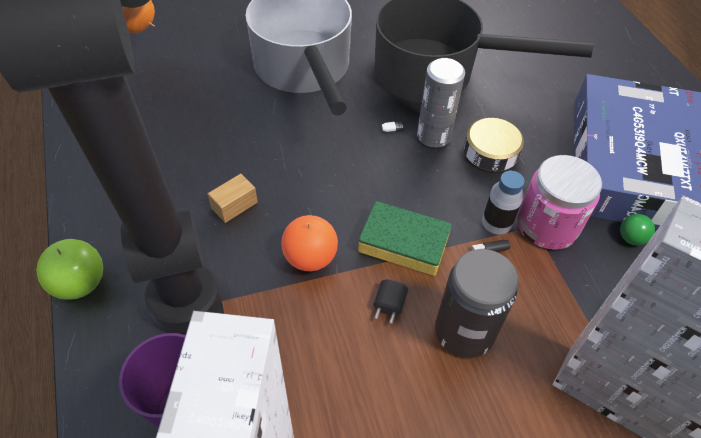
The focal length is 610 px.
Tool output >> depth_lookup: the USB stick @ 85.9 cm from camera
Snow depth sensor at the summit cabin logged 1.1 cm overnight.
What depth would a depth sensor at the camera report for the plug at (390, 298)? 67.9 cm from the camera.
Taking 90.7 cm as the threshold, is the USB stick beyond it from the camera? no
